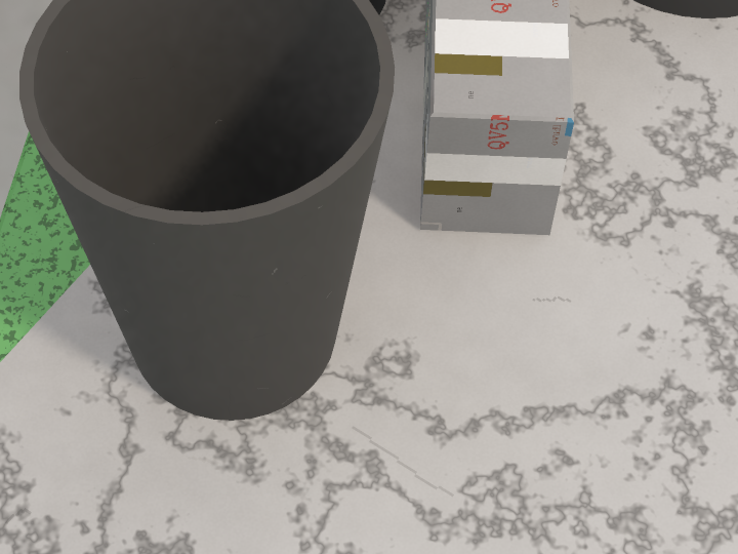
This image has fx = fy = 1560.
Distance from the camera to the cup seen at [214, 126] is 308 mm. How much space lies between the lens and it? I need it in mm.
308 mm
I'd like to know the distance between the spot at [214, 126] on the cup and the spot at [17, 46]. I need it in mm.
772 mm
